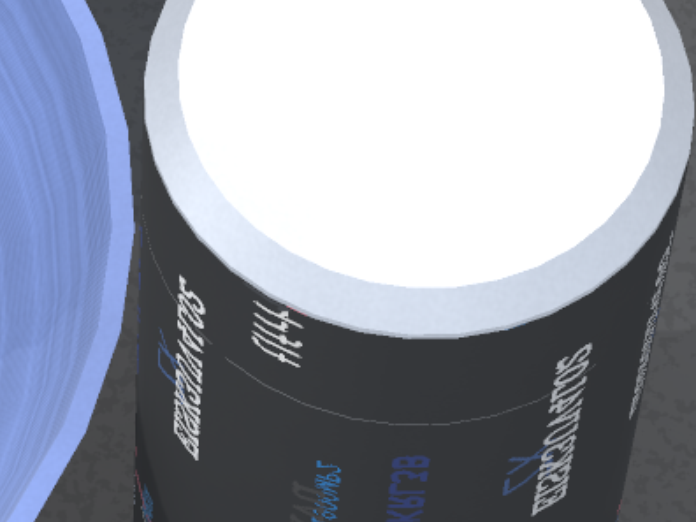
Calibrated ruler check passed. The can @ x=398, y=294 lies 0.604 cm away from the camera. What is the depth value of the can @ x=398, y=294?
Roughly 0.604 meters. The 0.604 cm figure must have the wrong number or unit.
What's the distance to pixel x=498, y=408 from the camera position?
0.625 meters
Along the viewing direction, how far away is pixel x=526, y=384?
0.622 meters
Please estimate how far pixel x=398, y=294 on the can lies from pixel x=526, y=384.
0.026 meters
